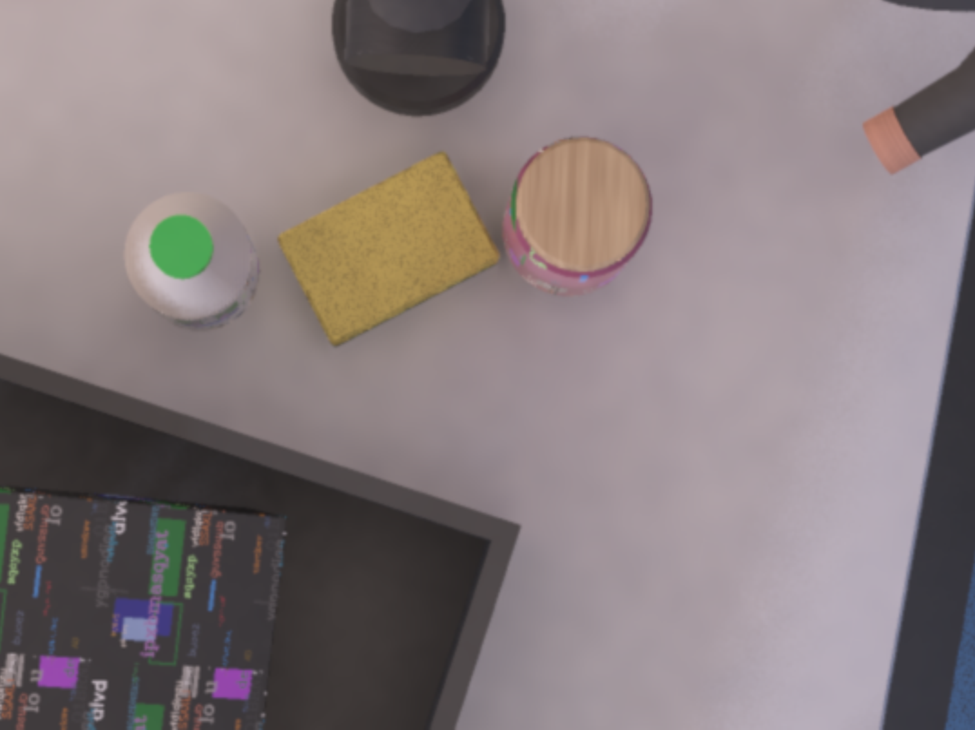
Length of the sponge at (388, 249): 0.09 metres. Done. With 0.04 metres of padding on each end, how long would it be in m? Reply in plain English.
That would be 0.17 metres.
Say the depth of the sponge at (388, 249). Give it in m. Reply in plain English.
The scene depth at the sponge at (388, 249) is 1.58 metres.
